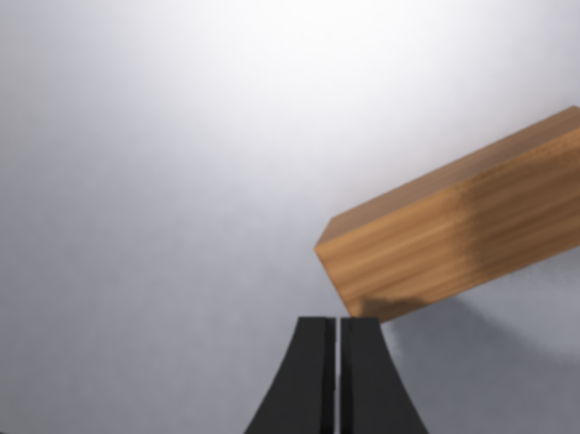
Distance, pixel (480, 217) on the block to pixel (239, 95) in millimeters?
Around 94 mm, point to point.
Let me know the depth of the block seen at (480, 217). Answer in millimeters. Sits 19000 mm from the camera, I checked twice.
19000 mm can't be right. It looks like about 154 mm.
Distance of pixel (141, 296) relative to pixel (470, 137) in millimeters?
The distance is about 142 mm.
